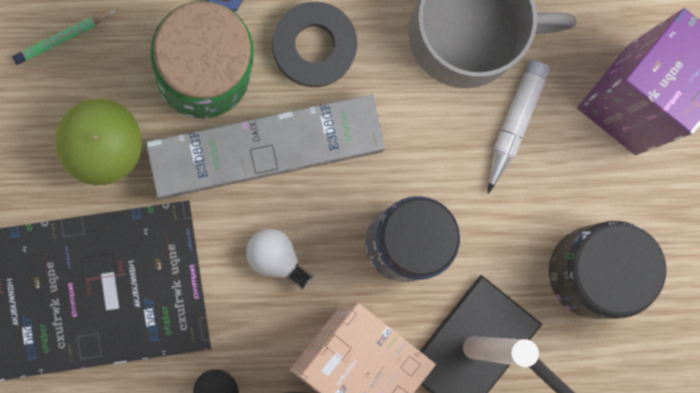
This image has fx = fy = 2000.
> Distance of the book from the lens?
1.6 meters
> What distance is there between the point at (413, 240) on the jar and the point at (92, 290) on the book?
0.28 meters
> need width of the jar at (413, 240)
0.06 meters
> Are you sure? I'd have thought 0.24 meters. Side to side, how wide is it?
0.06 meters
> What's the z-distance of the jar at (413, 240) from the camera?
1.48 meters
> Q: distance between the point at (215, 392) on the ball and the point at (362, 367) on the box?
0.18 meters
